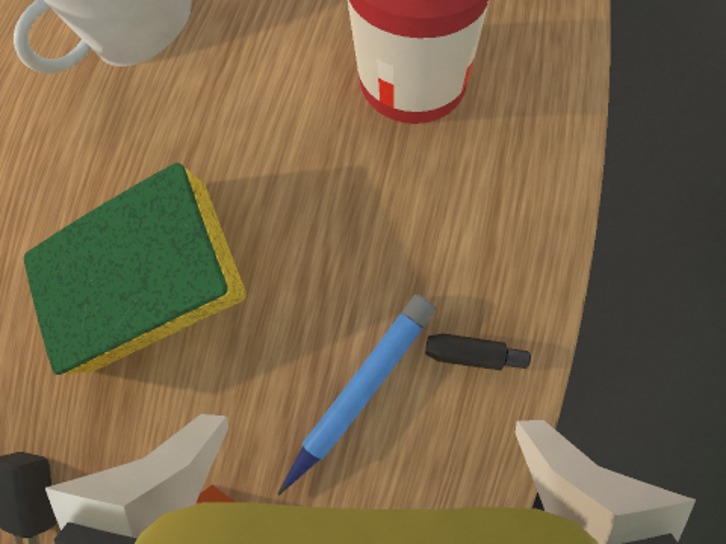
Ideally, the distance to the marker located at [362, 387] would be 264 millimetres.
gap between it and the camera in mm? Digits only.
225

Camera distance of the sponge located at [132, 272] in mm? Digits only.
217

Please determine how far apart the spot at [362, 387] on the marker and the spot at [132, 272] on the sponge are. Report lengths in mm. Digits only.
127

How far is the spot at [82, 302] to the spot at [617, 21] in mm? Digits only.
1596

